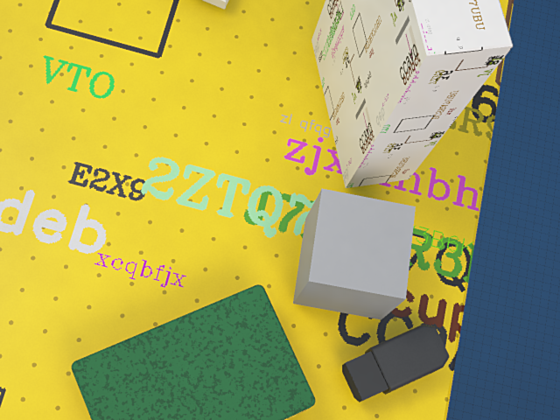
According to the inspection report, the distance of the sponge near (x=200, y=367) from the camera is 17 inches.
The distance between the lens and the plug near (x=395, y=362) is 17.9 inches.
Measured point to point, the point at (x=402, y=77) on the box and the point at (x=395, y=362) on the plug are 5.8 inches apart.
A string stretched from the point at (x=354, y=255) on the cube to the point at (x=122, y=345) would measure 4.6 inches.
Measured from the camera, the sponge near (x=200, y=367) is 17 inches away.
